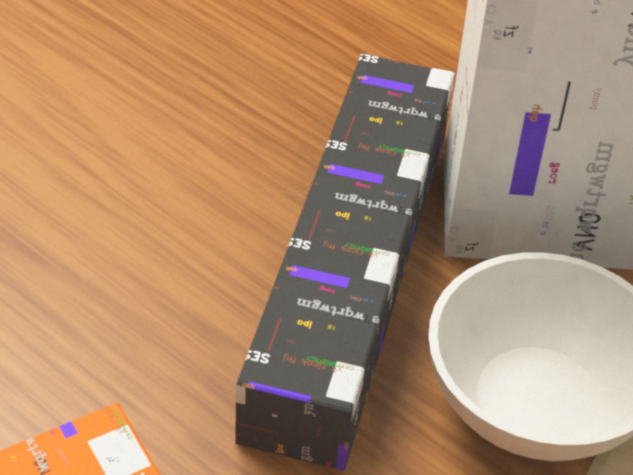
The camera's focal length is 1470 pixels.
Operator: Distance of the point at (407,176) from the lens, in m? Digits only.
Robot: 0.571
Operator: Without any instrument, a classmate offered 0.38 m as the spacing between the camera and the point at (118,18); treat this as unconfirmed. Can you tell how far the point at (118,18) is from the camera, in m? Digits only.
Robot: 0.686
